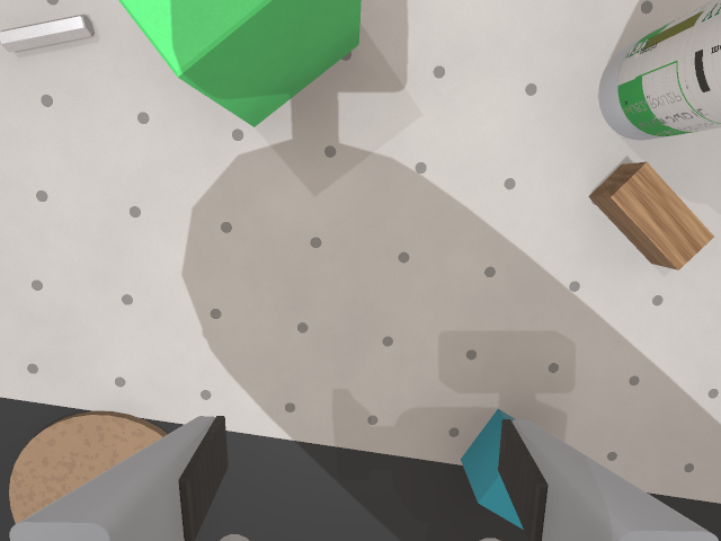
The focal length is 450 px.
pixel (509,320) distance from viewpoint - 22 cm
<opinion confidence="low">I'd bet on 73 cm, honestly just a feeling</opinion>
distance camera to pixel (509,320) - 22 cm
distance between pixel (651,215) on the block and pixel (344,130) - 14 cm
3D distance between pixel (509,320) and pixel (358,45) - 14 cm
